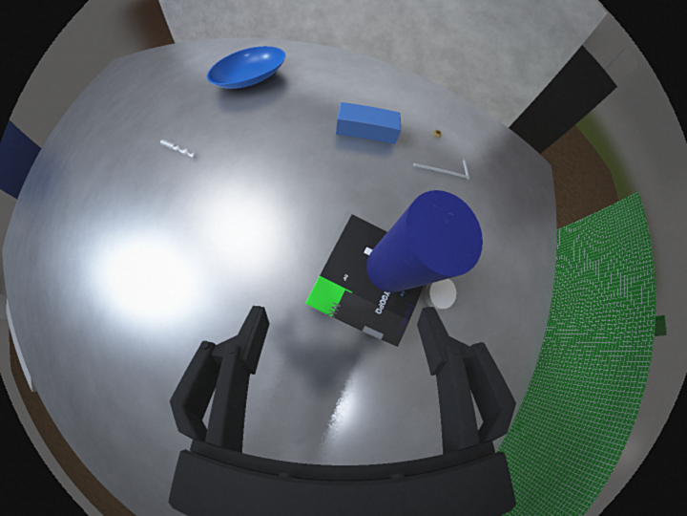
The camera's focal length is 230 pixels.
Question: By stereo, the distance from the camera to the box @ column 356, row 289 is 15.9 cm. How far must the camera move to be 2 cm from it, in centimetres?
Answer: 13.9

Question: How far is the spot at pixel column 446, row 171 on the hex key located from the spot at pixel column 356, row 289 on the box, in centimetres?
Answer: 17.2

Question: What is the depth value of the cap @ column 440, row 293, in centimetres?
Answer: 18.3

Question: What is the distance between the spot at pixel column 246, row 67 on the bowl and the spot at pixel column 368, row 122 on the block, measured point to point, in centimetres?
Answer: 24.7

